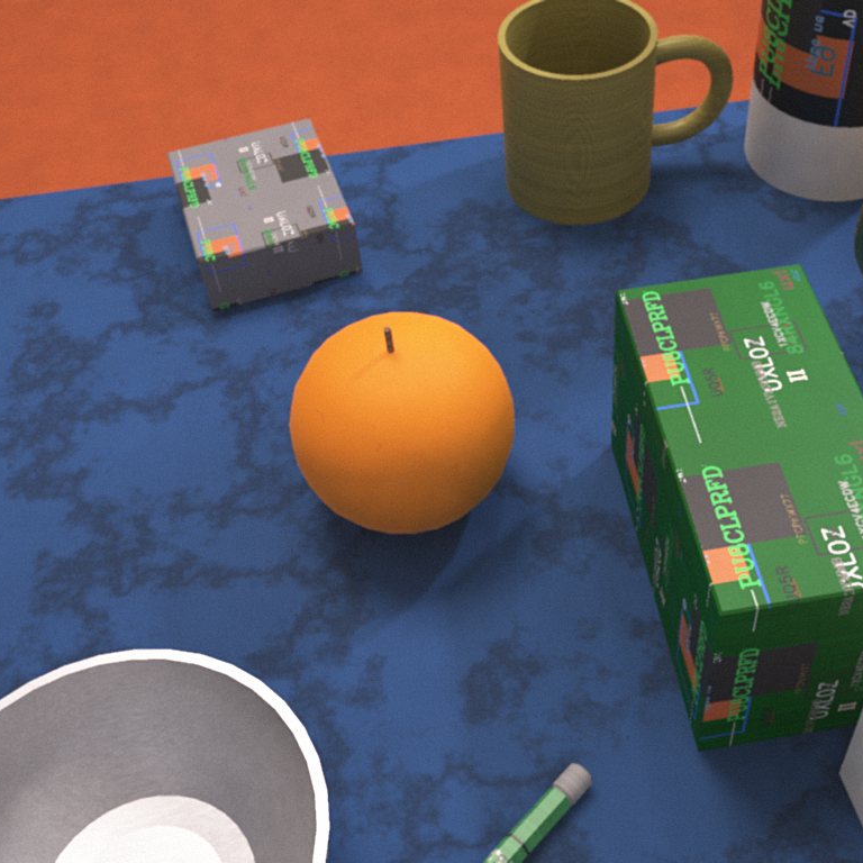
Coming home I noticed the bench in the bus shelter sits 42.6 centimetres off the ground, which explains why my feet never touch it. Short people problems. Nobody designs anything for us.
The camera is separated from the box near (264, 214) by 52.6 centimetres.
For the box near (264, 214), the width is 6.7 centimetres.
